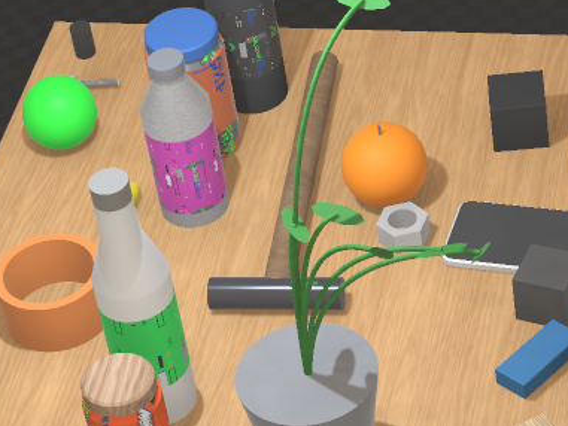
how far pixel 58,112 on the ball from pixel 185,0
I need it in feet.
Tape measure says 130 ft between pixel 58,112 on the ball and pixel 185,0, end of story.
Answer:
About 4.7 ft, going by the photo. Is 130 ft a typo?
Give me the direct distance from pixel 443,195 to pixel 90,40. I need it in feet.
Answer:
Approximately 1.3 ft
